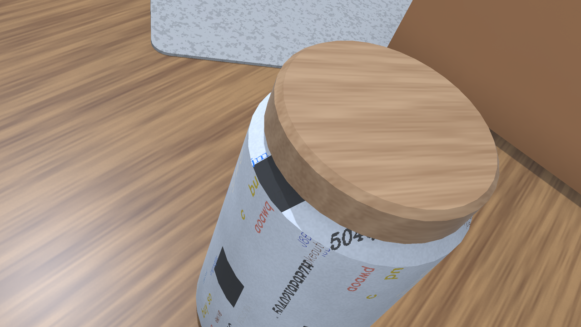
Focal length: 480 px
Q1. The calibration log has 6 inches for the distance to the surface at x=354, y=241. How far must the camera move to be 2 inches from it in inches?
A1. 4 inches

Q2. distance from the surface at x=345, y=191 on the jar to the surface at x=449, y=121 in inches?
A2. 2 inches

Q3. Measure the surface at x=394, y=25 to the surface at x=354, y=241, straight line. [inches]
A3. 17 inches

